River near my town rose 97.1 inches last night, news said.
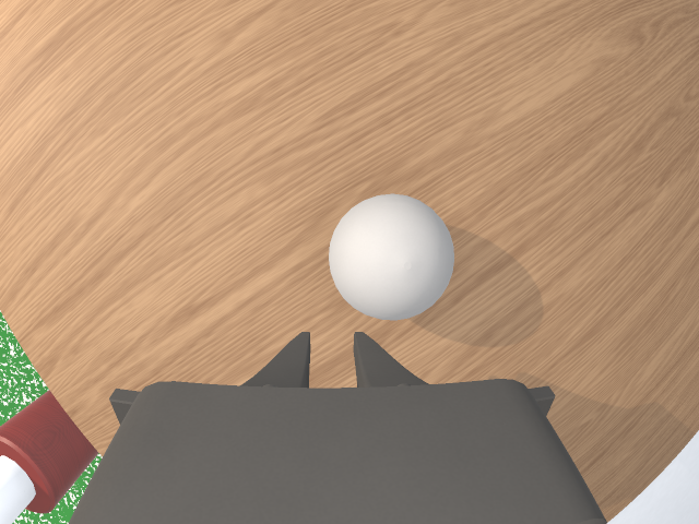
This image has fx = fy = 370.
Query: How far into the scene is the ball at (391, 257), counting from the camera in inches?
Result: About 6 inches.
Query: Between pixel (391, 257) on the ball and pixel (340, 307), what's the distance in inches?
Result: About 2.9 inches.
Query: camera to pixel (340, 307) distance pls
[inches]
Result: About 8.5 inches.
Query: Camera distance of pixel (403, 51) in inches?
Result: About 7.9 inches.
